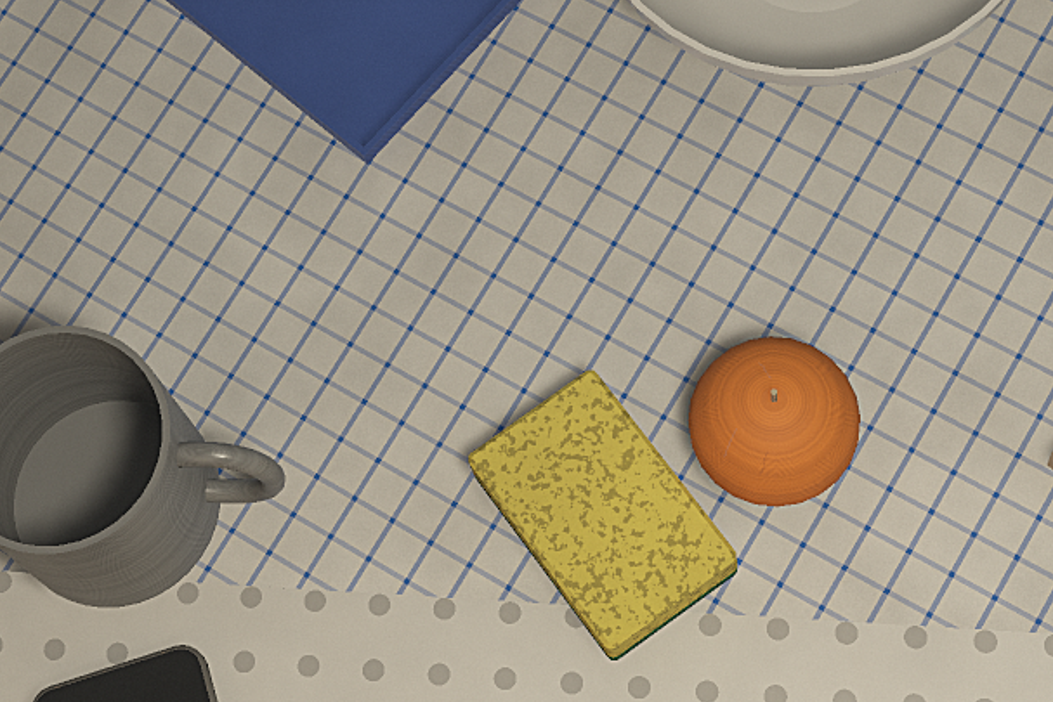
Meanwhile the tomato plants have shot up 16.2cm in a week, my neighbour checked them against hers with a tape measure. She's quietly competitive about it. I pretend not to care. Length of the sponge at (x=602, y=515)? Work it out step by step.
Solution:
Distance ≈ 101.6 cm
Endpoints: (529, 412), (678, 614)
Apparent size = √((678 - 529)² + (614 - 412)²) = 251 px
Focal length ≈ 2550 px
Actual size = distance × apparent size / focal length = 101.6 × 251 / 2550 = 10.0 cm
